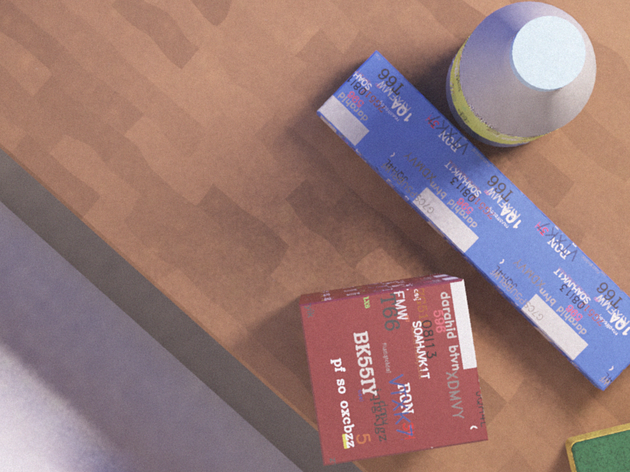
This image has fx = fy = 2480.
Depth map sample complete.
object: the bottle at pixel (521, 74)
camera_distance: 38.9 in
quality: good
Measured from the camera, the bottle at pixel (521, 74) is 38.9 in away.
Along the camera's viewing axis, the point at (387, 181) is 46.8 in out.
